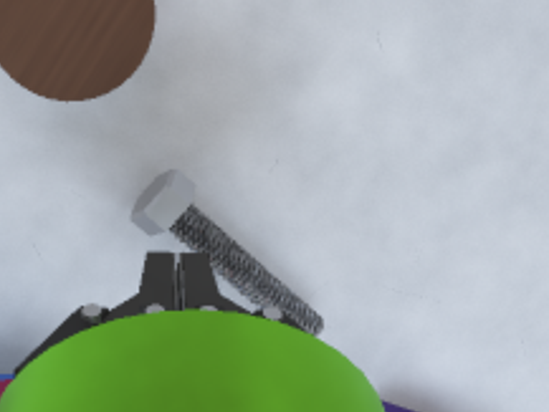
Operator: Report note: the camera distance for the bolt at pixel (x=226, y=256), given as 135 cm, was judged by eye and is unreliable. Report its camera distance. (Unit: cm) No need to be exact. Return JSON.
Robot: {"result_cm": 26}
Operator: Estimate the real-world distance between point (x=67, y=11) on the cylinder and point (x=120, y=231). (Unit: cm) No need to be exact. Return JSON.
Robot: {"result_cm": 10}
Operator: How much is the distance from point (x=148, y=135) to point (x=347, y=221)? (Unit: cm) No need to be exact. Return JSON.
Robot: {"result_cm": 10}
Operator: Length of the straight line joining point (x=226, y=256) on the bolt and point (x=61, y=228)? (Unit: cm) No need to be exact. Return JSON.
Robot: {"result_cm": 7}
